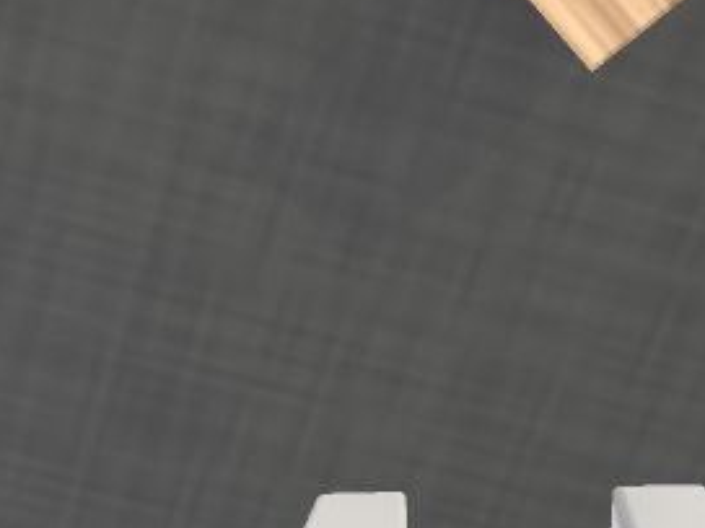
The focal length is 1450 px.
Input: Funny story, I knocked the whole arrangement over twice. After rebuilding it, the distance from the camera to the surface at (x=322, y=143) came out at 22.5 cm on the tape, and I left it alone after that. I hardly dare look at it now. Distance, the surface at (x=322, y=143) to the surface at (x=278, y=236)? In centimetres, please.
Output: 1.8 centimeters
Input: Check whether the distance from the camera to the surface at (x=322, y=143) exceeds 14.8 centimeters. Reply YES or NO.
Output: YES
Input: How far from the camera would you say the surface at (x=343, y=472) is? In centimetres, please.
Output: The camera is 25.2 centimeters from the surface at (x=343, y=472).
